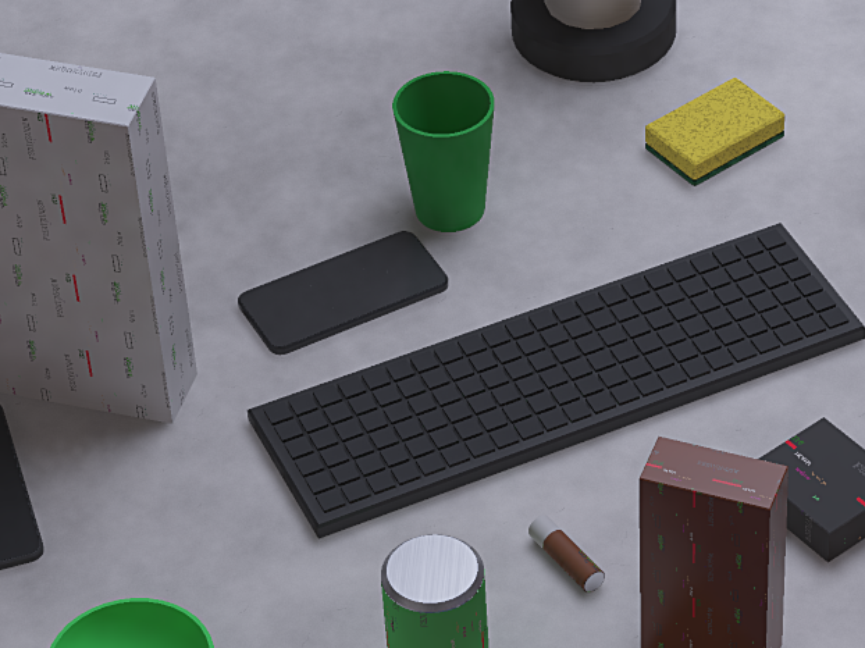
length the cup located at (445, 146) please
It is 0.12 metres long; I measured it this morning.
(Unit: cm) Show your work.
Real span = 12.0 cm (given)
Answer: 12.0 cm
